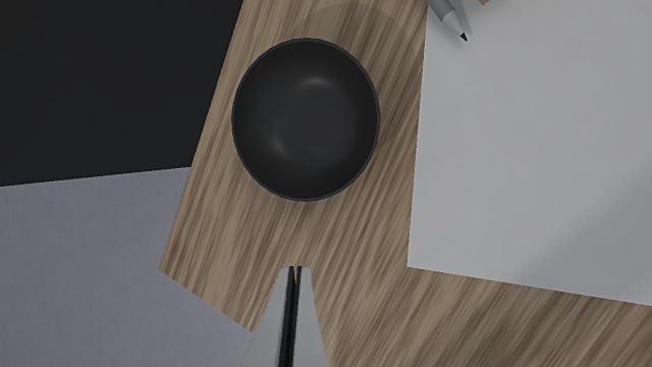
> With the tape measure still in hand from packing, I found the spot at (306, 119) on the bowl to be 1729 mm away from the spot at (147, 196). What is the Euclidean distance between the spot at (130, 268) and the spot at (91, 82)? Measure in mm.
roughly 1600 mm
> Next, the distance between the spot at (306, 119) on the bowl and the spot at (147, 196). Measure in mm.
1729 mm
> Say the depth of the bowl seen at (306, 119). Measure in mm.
roughly 465 mm
